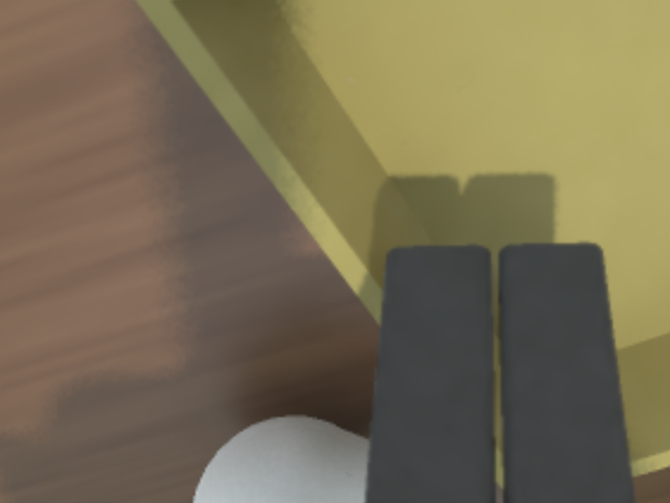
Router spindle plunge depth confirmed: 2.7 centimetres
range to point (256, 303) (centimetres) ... 18
